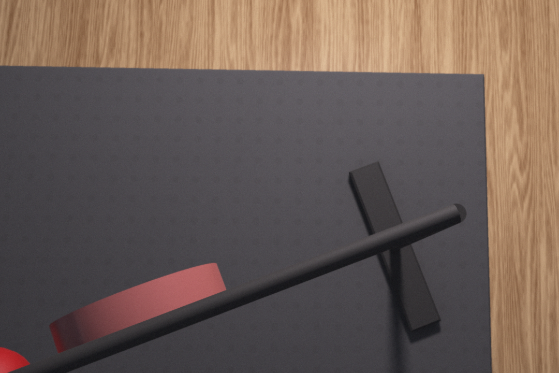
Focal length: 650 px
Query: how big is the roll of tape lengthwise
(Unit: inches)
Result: 3.8 inches
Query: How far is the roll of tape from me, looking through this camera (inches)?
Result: 13.3 inches
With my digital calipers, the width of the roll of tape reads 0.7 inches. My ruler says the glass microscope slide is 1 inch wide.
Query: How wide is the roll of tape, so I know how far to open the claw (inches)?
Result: 0.7 inches
